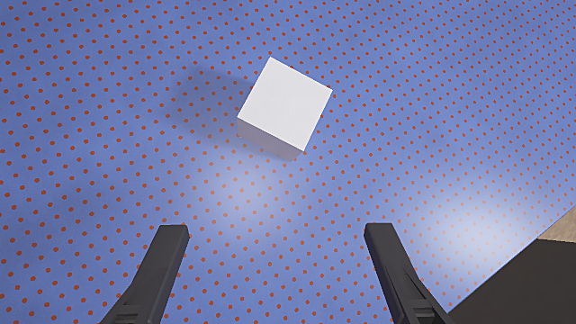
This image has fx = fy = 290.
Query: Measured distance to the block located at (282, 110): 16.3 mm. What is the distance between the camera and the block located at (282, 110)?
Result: It looks closer to 16.3cm, so I'd double-check that 16.3 mm.
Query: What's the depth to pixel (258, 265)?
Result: 18.7cm
